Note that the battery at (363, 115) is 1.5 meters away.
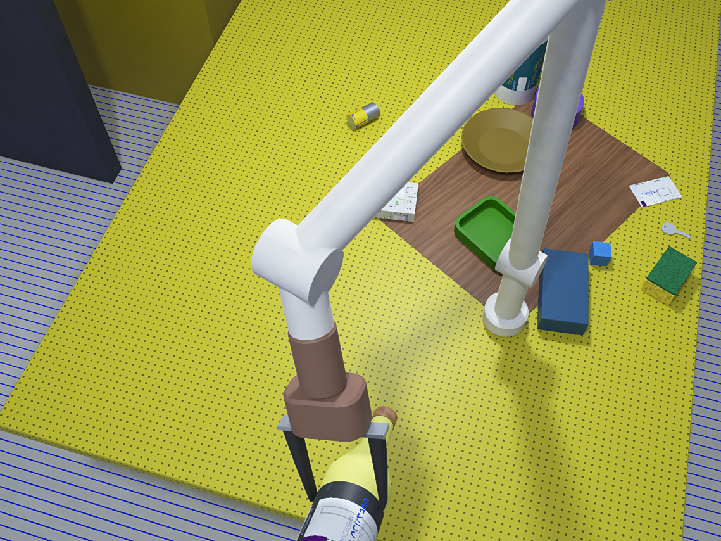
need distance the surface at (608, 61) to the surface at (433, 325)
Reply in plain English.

Straight-line distance, the surface at (608, 61) to the surface at (433, 325): 0.7 meters.

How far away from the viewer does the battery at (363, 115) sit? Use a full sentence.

Measured from the camera, the battery at (363, 115) is 1.5 meters away.

